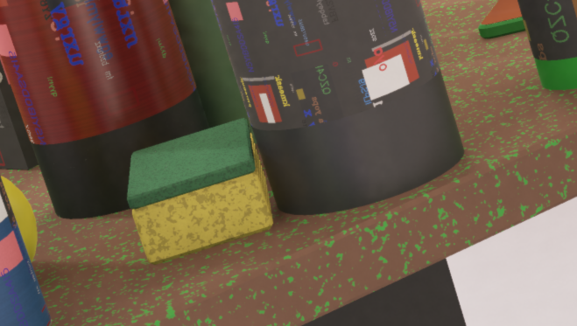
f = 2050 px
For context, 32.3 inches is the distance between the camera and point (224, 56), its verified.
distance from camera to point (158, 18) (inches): 31.1
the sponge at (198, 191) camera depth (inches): 27.4
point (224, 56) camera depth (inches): 32.3
